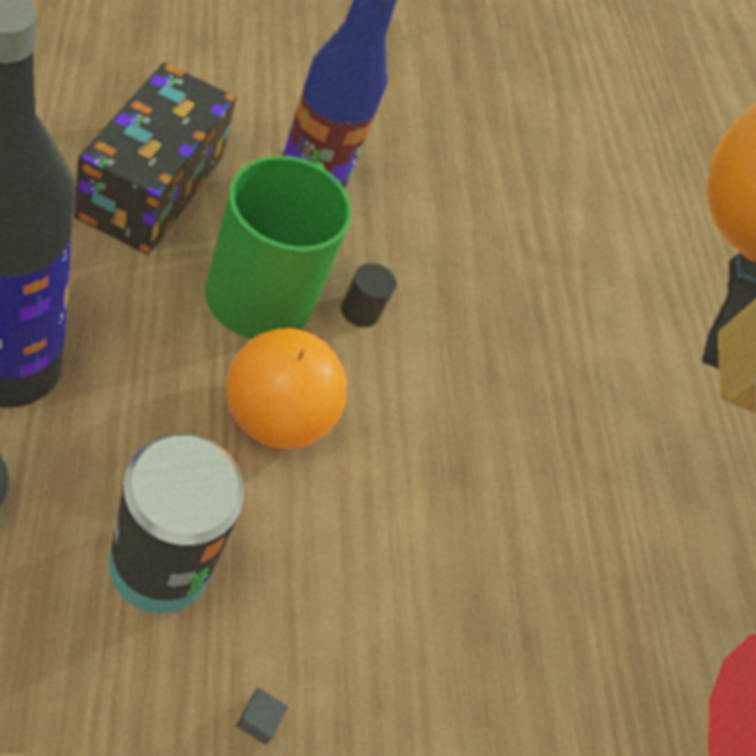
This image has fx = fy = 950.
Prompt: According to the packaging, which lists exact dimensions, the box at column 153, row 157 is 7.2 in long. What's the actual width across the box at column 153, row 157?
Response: The width of the box at column 153, row 157 is 4.4 in.

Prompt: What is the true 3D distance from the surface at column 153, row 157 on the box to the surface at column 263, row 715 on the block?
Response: Taking depth into account, the surface at column 153, row 157 on the box and the surface at column 263, row 715 on the block are 19.2 in apart.

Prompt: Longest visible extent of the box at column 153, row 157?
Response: The true length of the box at column 153, row 157, not its pixel size, is 7.2 in.

